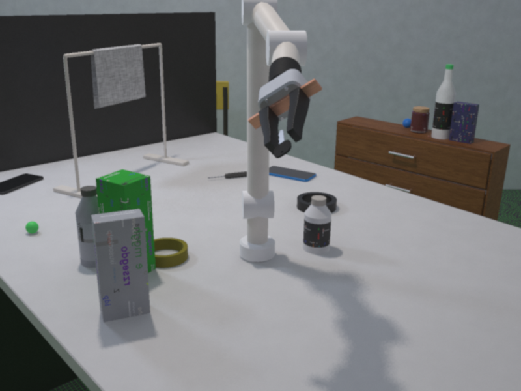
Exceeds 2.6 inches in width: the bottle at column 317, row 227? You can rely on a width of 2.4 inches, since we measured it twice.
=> No
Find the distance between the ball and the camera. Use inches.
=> About 55.4 inches
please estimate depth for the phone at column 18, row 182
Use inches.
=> About 69.3 inches
